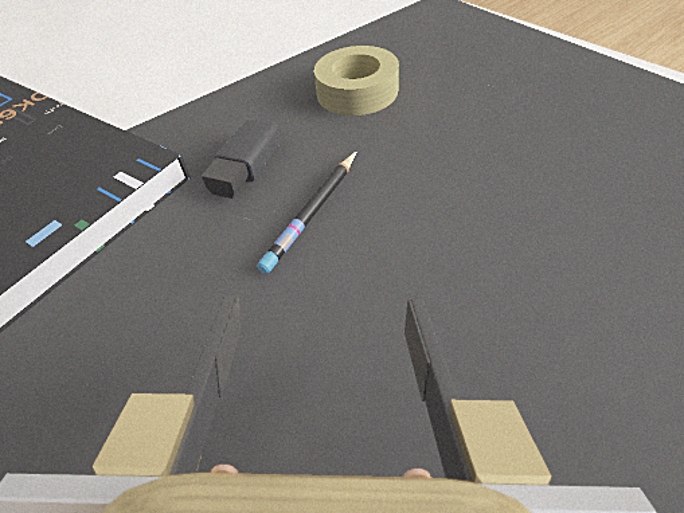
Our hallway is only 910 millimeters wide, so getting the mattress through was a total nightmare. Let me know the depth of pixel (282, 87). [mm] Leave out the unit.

339

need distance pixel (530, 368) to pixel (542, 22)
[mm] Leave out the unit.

2024

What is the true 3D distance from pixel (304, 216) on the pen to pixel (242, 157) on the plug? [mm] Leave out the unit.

54

